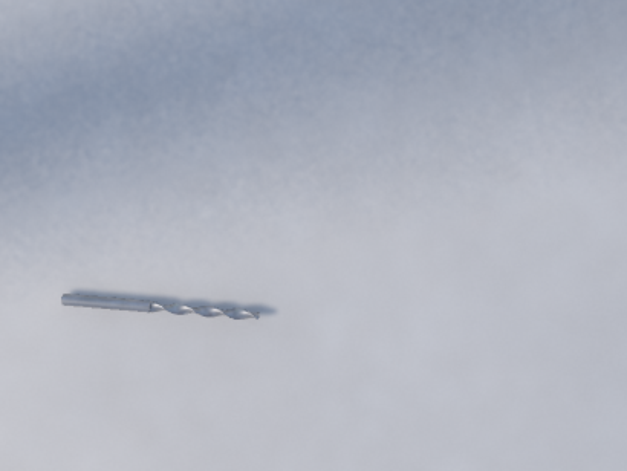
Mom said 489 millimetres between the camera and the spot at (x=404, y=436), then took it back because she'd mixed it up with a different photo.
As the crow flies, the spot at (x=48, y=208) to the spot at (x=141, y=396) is 62 millimetres.
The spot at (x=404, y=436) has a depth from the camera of 225 millimetres.
